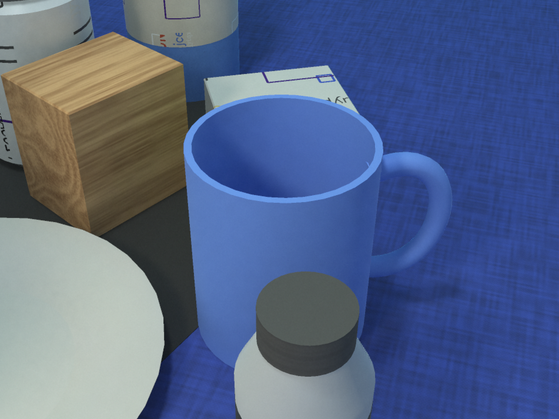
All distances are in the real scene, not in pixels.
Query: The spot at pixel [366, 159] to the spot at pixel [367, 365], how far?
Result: The spot at pixel [366, 159] and the spot at pixel [367, 365] are 4 in apart.
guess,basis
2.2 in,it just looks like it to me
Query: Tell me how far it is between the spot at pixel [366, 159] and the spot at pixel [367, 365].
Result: The Euclidean distance from the spot at pixel [366, 159] to the spot at pixel [367, 365] measures 4 in.
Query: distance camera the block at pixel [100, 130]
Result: The block at pixel [100, 130] has a depth from the camera of 13.9 in.
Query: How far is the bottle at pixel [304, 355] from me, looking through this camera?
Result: The bottle at pixel [304, 355] is at a depth of 8 in.
